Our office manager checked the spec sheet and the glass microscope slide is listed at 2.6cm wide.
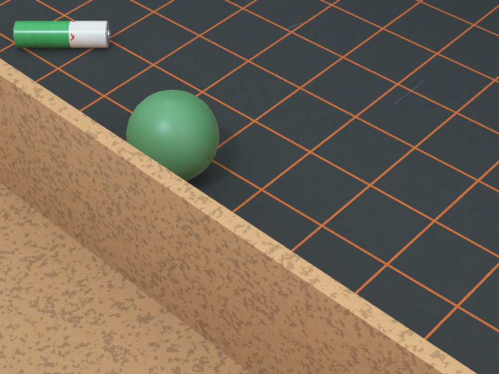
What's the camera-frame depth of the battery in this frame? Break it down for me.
Real size ≈ 1.4 cm
Edges: (62, 21), (62, 47)
Size in pixels = 47 − 21 = 26 px
Focal length ≈ 1080 px
Depth = focal length × real size / size in pixels = 1080 × 1.4 / 26 = 58.2 cm
